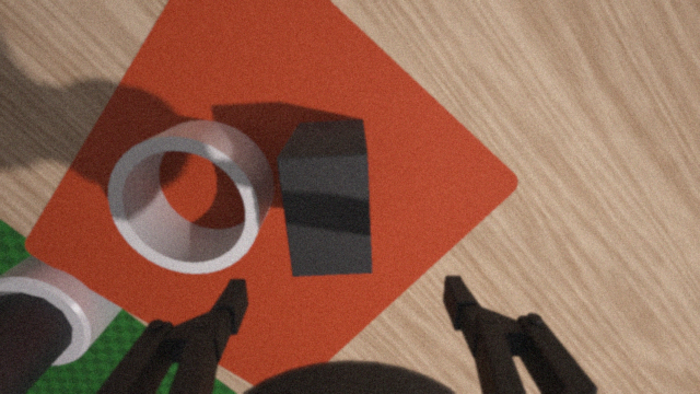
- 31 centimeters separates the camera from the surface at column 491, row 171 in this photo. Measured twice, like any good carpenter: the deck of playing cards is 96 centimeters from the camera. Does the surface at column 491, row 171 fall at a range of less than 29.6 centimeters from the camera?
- no
